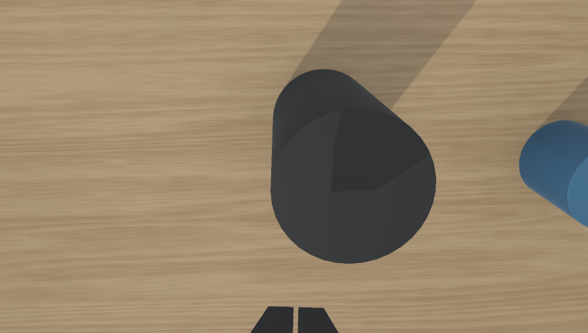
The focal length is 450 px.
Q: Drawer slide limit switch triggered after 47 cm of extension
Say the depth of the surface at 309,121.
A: Roughly 10.6 cm.
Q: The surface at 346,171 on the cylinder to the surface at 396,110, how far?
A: About 8.5 cm apart.
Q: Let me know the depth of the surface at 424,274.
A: Close to 21.1 cm.
